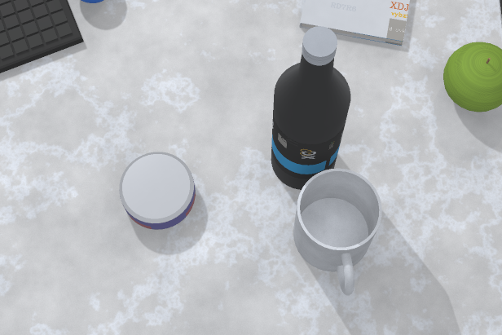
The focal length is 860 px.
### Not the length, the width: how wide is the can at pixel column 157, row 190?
Approximately 8.4 cm.

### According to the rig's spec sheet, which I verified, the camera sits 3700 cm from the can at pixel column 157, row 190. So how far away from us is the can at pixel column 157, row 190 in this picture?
That 3700 cm doesn't fit this picture. I'd estimate 97 cm.

